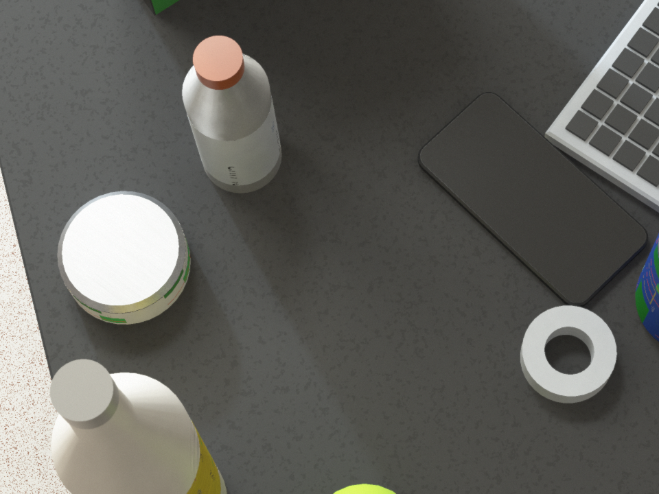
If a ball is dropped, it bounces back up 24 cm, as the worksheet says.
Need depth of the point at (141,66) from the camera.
114.9 cm
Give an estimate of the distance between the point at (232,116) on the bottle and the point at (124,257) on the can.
13.1 cm
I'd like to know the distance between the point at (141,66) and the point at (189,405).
24.9 cm
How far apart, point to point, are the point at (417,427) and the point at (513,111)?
22.9 cm
